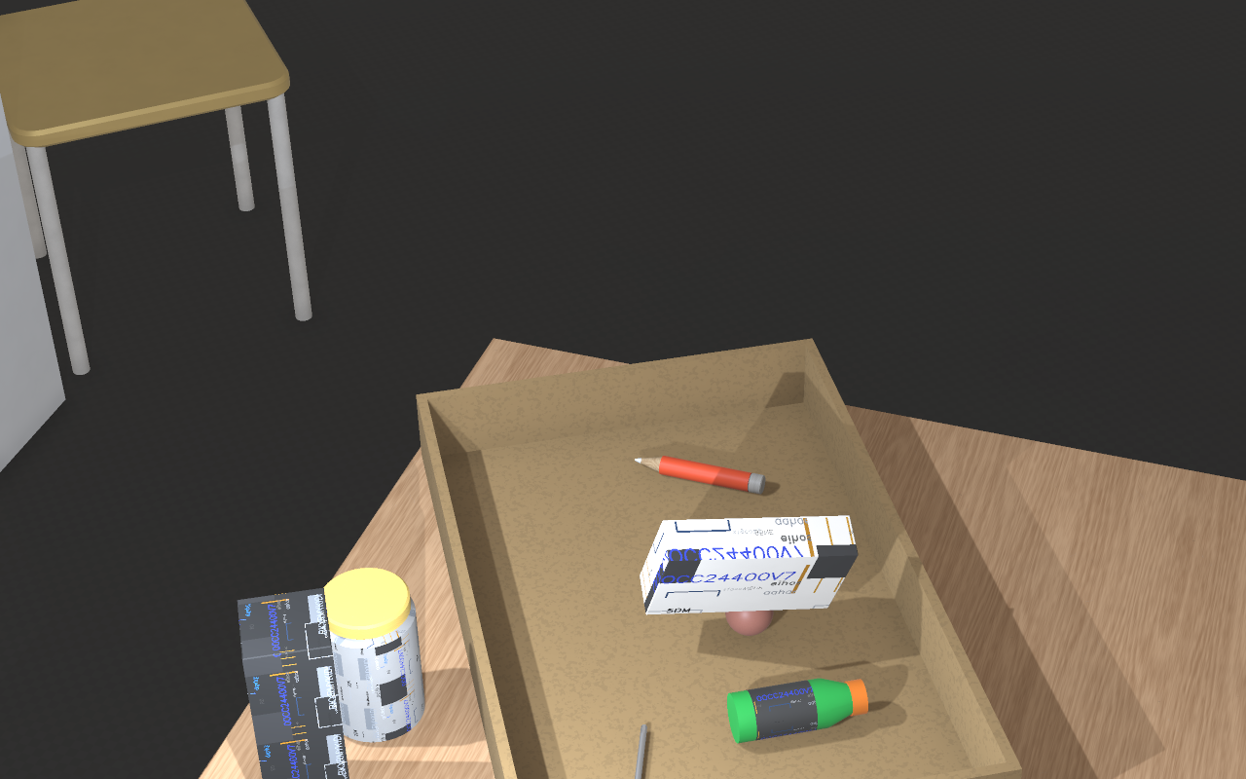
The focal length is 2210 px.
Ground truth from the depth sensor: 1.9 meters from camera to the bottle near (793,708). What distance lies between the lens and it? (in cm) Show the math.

Depth ≈ 190.0 cm (from the question)
Answer: 190.0 cm
